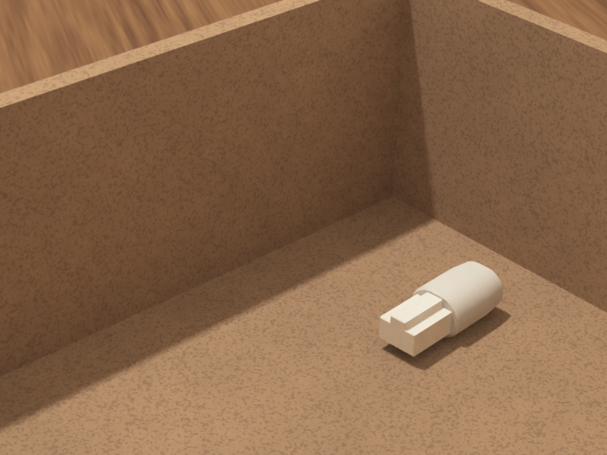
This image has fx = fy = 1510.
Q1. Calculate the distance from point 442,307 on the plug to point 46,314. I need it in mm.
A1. 100 millimetres.

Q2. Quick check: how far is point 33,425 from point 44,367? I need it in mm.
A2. 23 millimetres.

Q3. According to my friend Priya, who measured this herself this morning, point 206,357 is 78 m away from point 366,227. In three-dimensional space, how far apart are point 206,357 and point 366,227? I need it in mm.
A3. That 78 m doesn't fit this picture. I'd estimate 78 millimetres.

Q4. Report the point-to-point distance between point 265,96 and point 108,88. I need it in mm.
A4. 53 millimetres.

